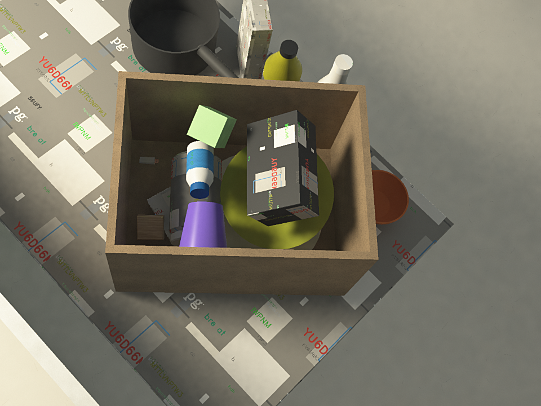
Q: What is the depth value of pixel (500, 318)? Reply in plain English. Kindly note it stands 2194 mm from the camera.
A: The range from the camera to pixel (500, 318) is 2194 mm.
